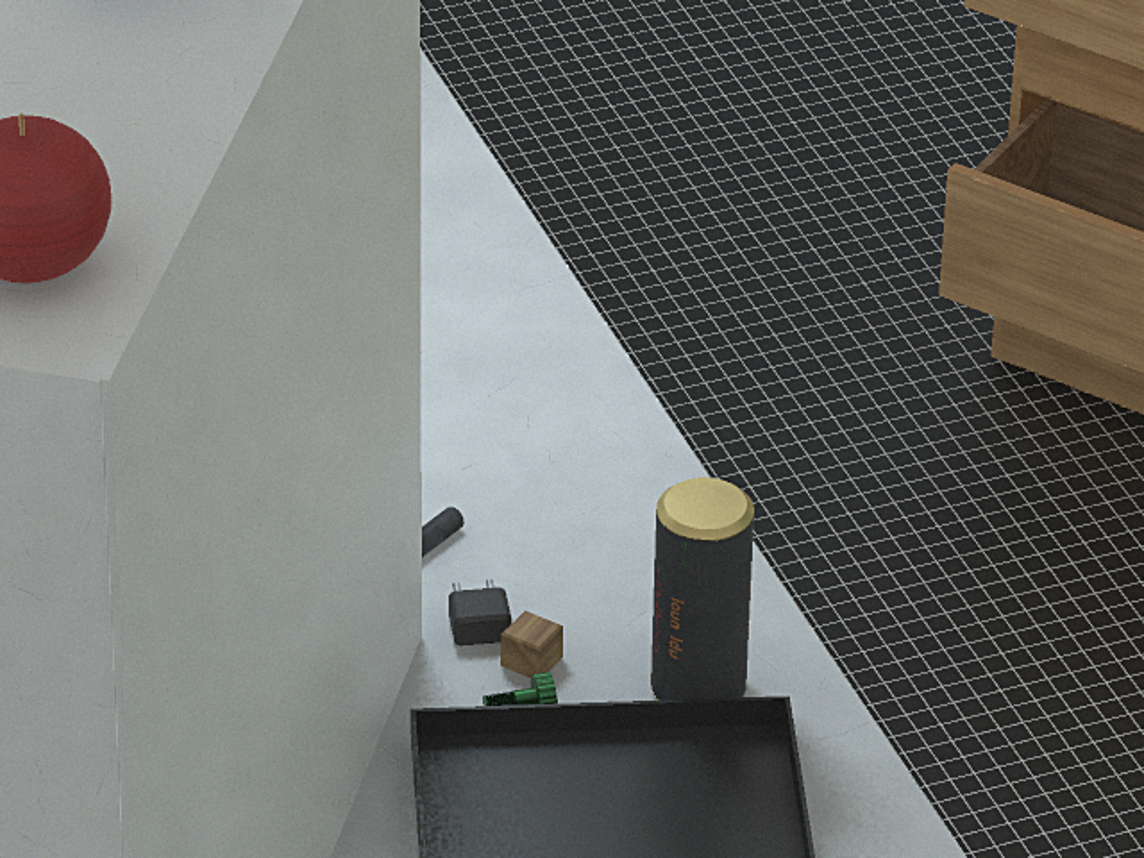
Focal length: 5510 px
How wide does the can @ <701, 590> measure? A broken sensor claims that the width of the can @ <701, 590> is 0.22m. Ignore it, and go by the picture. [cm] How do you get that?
Depth ≈ 300.5 cm
Opposite edges: (655, 587), (749, 591)
Span in the image = √((749 − 655)² + (591 − 587)²) = 94 px
Real span = depth × span in the image ÷ focal length = 300.5 × 94 ÷ 5510 = 5.1 cm
